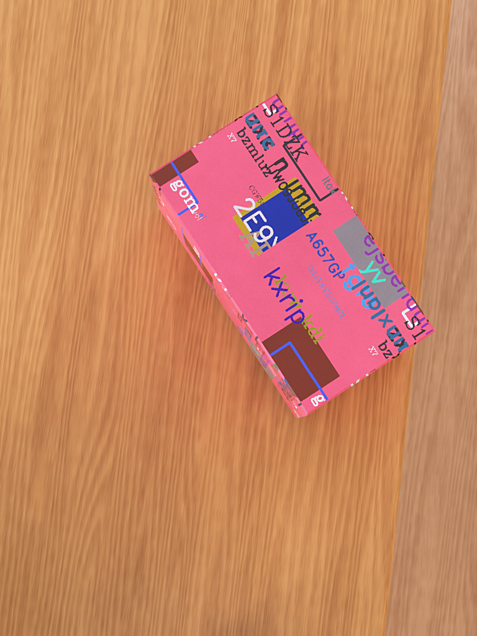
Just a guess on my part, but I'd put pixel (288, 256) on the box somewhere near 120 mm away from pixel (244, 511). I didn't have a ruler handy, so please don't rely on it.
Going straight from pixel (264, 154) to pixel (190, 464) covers 152 mm.
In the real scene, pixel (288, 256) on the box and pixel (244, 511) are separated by 133 mm, point to point.
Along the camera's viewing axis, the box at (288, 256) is 508 mm out.
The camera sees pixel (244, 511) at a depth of 576 mm.
